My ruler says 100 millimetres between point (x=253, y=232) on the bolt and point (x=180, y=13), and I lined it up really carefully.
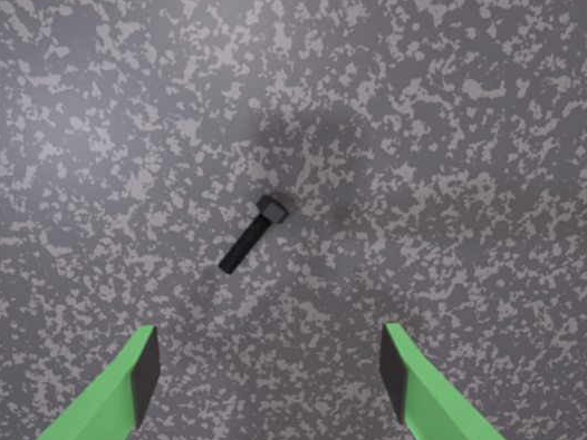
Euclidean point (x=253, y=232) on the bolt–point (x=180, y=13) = 100 millimetres
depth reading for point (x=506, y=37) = 197 millimetres
